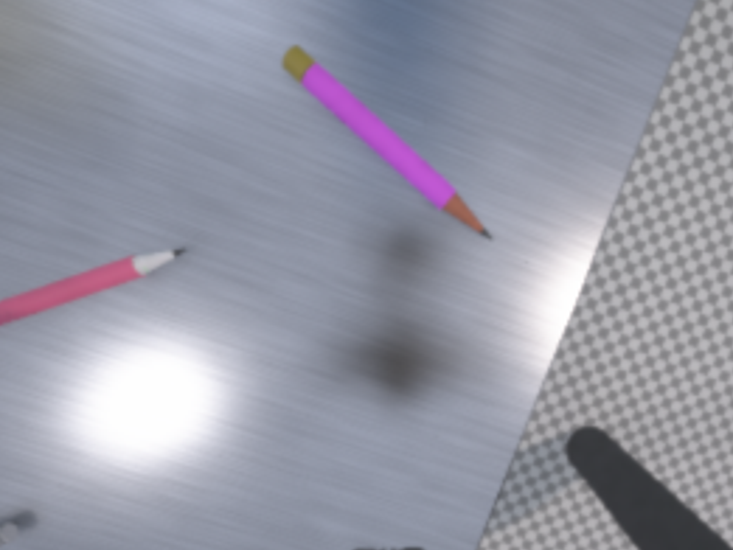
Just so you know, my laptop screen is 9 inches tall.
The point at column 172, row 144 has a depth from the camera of 8.5 inches.
